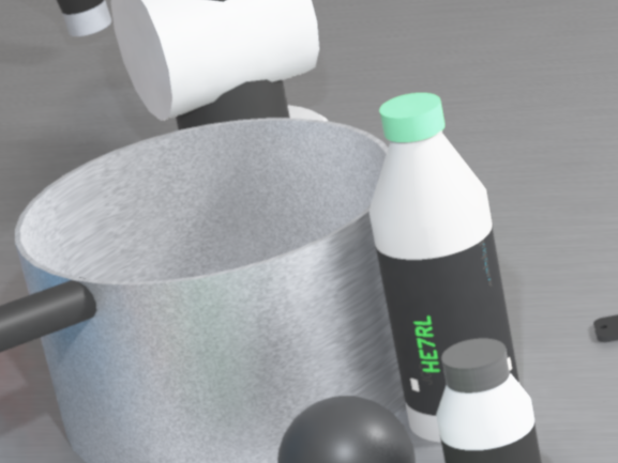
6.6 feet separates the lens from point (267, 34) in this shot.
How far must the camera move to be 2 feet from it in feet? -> 4.6
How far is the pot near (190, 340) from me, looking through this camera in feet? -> 5.6
